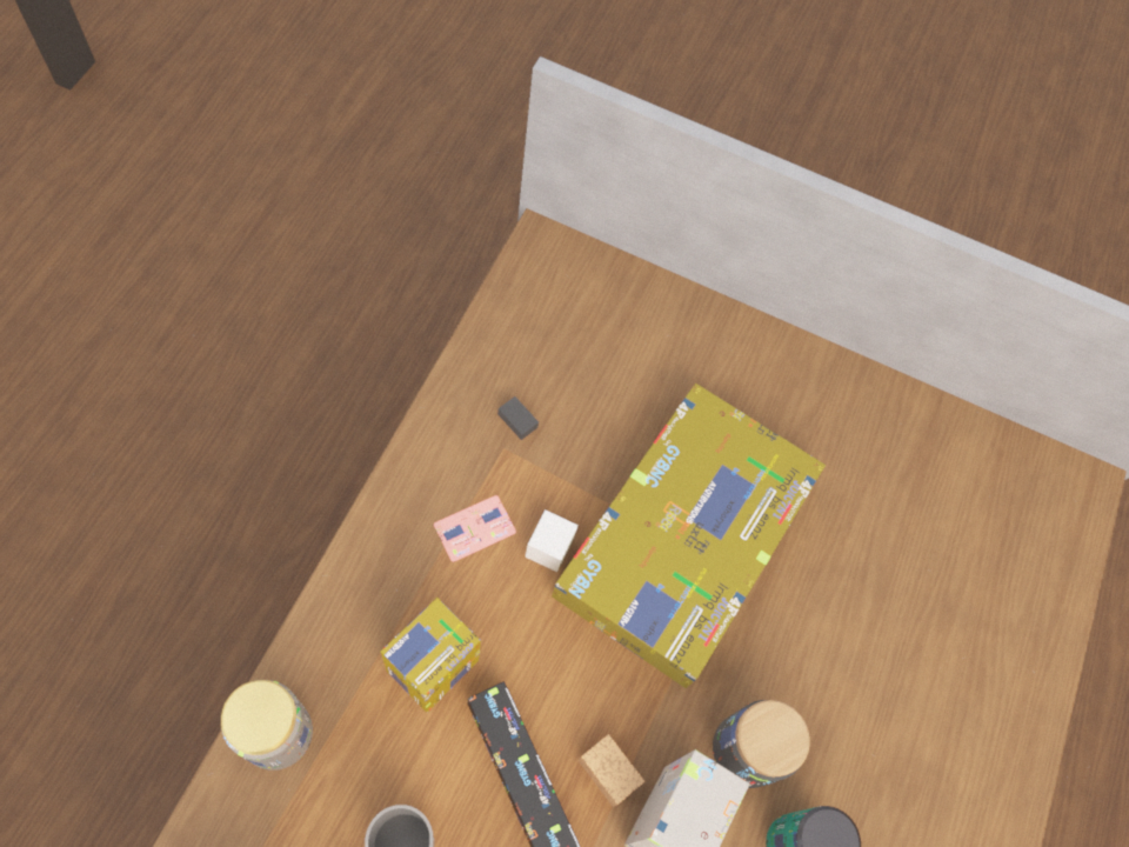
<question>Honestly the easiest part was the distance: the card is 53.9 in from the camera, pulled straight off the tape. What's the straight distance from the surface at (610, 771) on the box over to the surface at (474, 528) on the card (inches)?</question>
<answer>13.9</answer>
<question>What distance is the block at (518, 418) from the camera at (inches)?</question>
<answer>55.9</answer>
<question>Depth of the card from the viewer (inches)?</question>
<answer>53.9</answer>
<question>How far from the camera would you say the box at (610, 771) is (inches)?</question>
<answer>48.2</answer>
